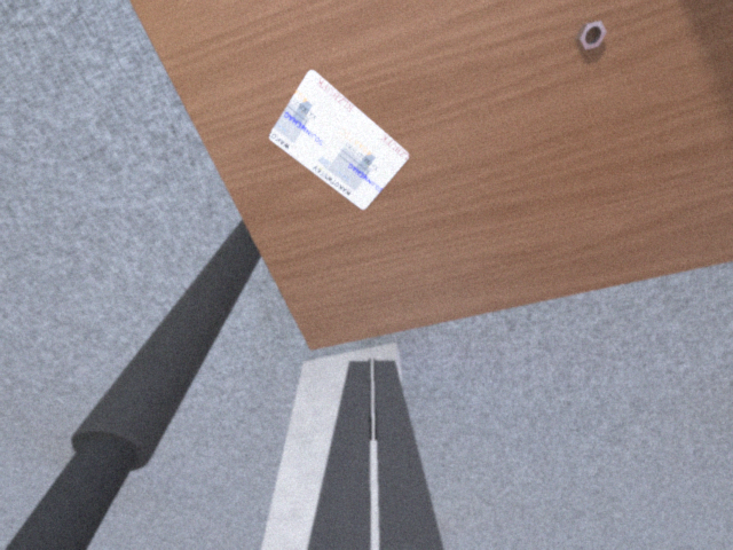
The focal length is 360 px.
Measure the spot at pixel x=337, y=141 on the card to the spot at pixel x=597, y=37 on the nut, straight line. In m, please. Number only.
0.17
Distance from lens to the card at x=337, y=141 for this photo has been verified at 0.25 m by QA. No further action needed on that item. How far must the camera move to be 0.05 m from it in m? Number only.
0.2
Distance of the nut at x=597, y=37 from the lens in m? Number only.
0.213
